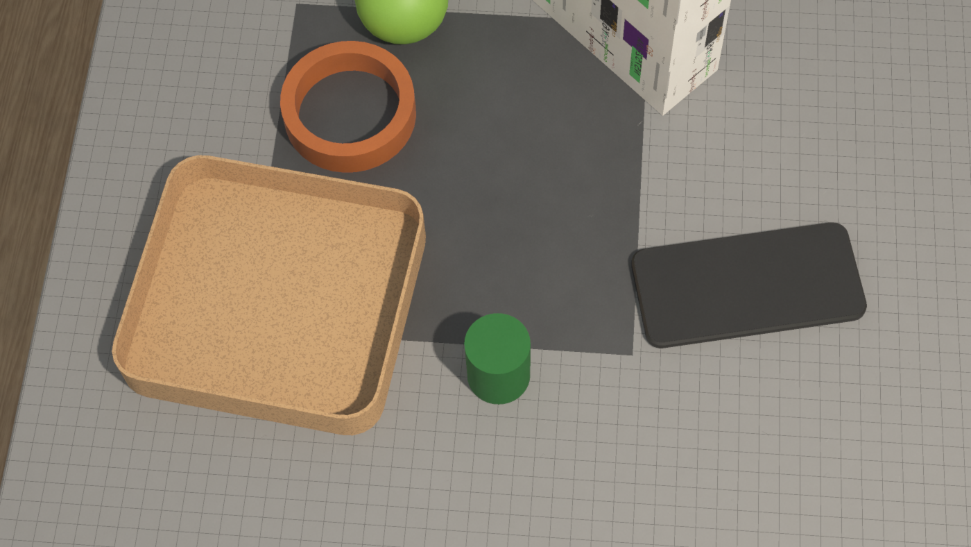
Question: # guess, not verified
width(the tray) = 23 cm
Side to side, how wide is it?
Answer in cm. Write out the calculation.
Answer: Depth: about 114.2 cm
Edge pixels: (138, 267), (406, 319)
Size in the image = sqrt((406 - 138)^2 + (319 - 267)^2) = 273 px
Focal length: about 1680 px
Actual size = depth * size in the image / focal length = 114.2 * 273 / 1680 = 18.6 cm
